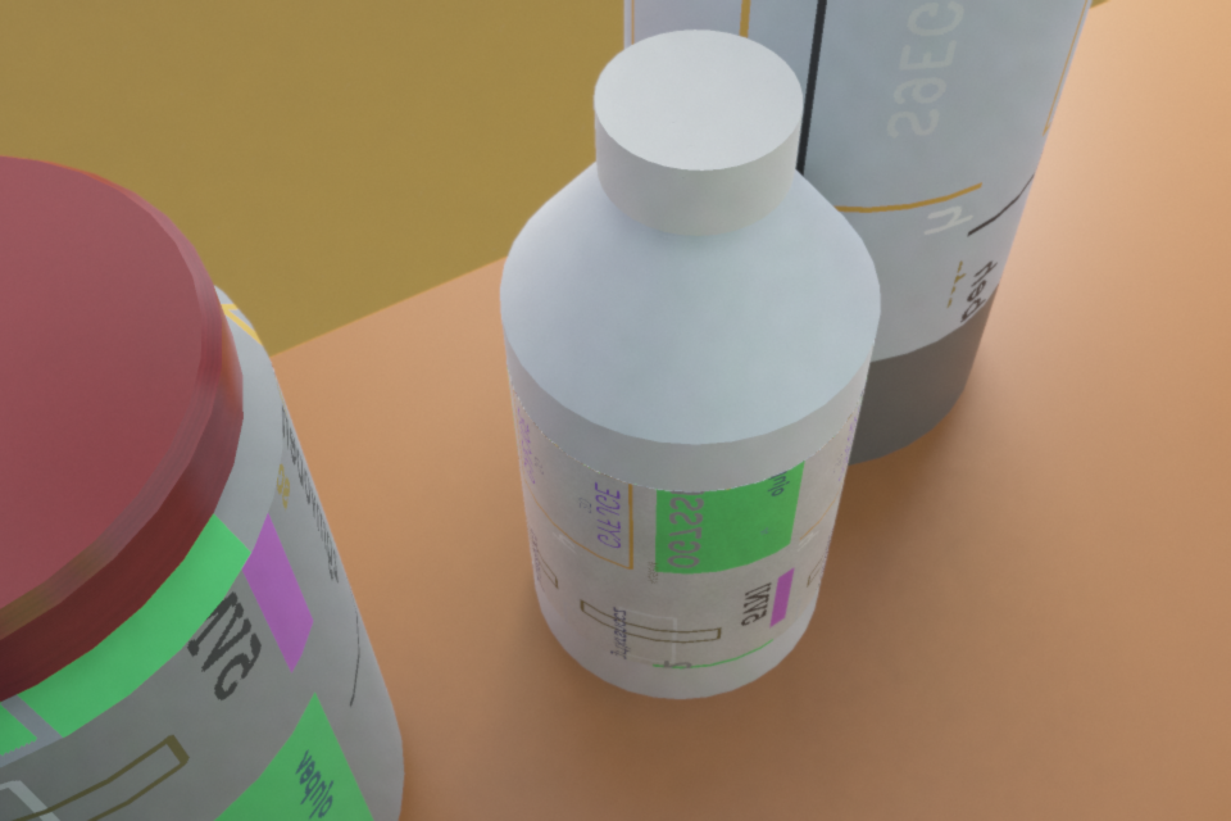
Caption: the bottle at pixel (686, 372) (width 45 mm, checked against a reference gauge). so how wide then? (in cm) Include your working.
Physical span ≈ 4.5 cm, as given
No estimate is needed, so the answer is 4.5 cm.
